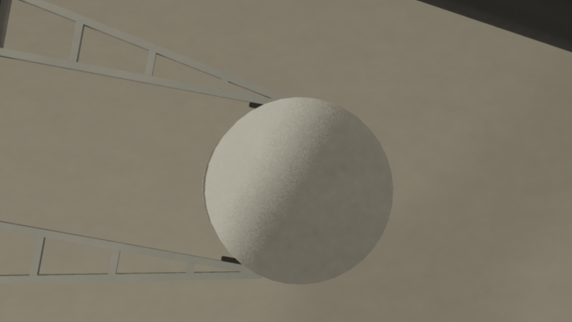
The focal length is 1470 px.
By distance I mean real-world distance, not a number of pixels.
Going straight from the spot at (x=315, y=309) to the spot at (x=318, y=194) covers 75.9 inches.
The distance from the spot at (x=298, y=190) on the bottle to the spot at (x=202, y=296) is 77.4 inches.
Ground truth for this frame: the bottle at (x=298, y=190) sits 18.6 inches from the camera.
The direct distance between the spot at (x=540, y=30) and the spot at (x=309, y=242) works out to 8.1 inches.
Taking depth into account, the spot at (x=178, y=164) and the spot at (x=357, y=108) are 16.1 inches apart.
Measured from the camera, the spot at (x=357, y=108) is 117.1 inches away.
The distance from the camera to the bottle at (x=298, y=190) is 18.6 inches.
